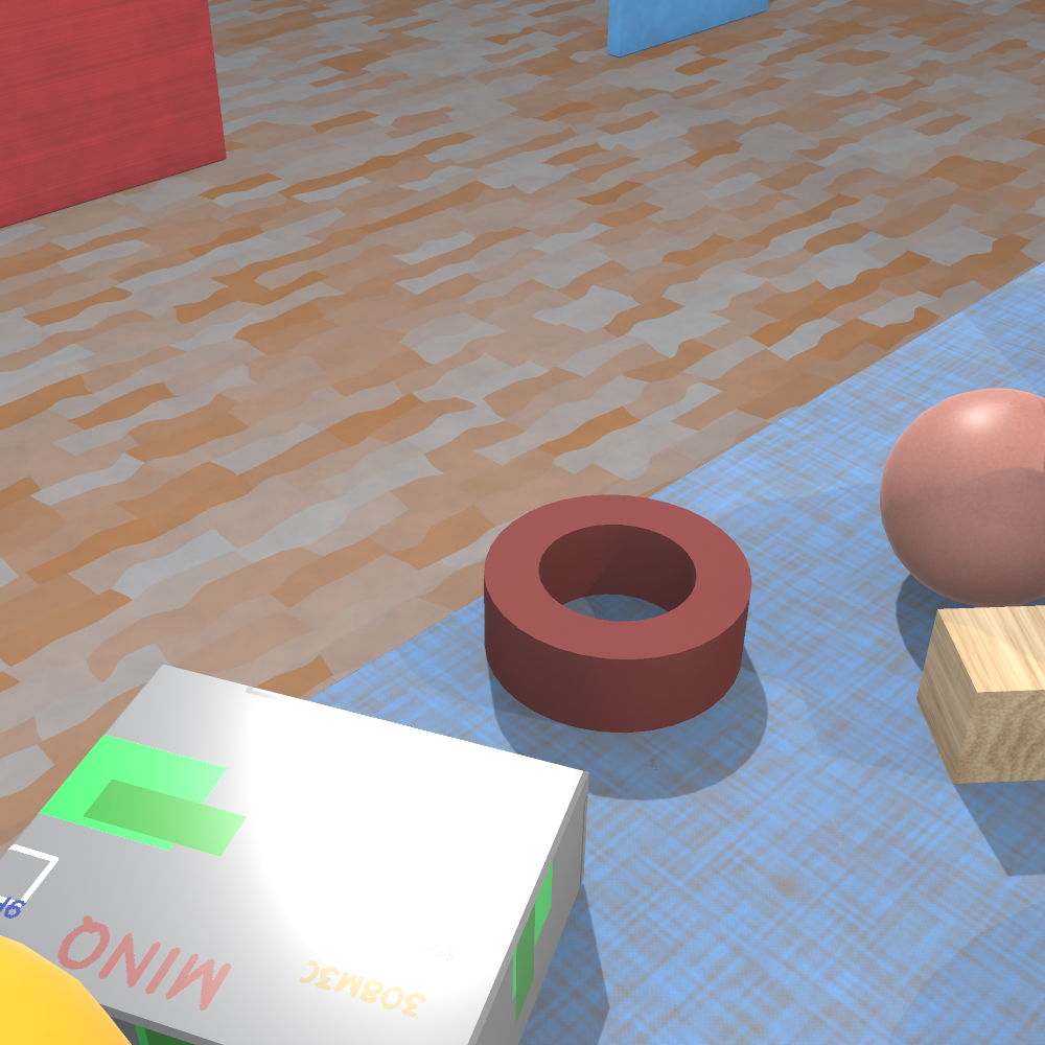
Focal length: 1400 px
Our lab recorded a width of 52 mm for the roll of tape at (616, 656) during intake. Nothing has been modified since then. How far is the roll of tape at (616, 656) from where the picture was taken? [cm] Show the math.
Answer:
Actual span = 5.2 cm (from the question)
Edges: (484, 613), (747, 613)
Apparent span = 747 - 484 = 263 px
Distance from the camera = focal length · actual span / apparent span = 1400 · 5.2 / 263 = 27.7 cm
